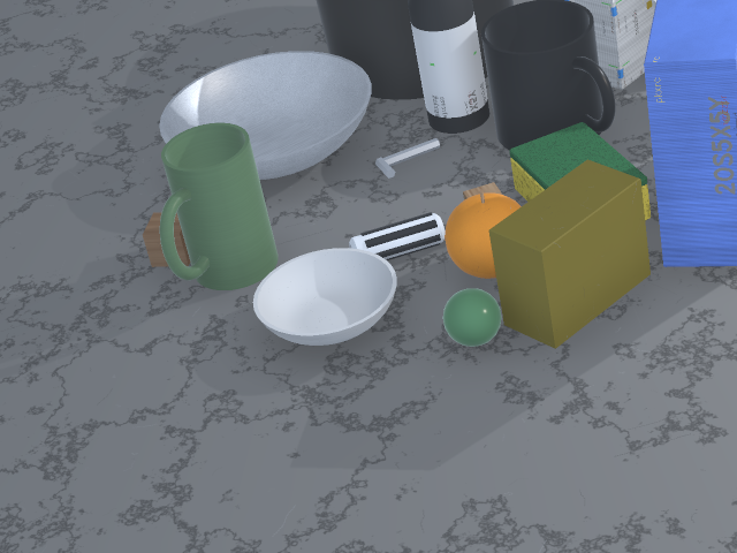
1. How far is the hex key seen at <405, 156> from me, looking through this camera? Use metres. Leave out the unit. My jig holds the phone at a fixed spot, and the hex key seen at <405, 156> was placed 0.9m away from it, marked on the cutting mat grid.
0.9
